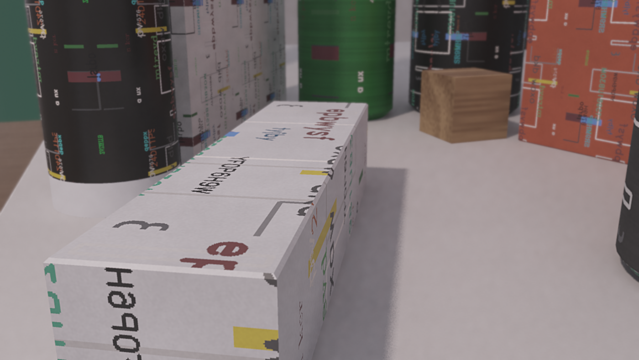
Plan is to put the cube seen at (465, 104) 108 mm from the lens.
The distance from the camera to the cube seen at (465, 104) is 375 mm.
